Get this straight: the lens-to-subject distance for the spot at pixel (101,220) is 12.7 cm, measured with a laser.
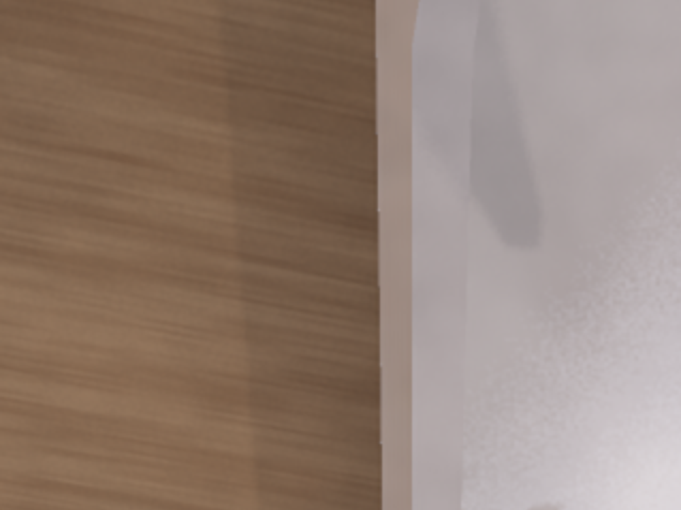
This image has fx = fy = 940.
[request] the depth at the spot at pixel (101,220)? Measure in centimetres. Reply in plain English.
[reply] The camera is 12.7 cm from the spot at pixel (101,220).
